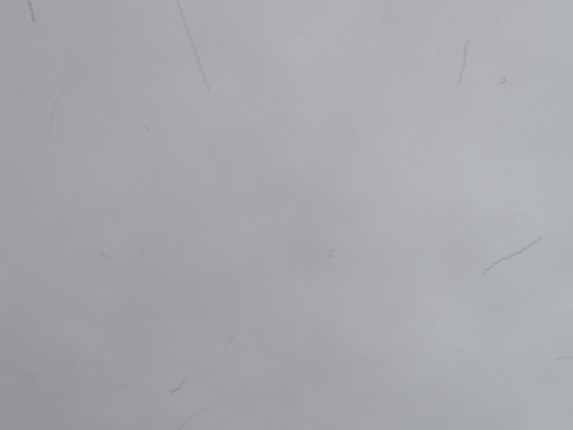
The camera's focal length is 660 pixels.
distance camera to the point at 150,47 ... 0.185 m
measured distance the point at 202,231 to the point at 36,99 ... 0.059 m
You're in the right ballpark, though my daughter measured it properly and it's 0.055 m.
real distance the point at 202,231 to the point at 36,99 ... 0.055 m
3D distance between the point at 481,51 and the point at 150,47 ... 0.082 m
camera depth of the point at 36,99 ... 0.187 m
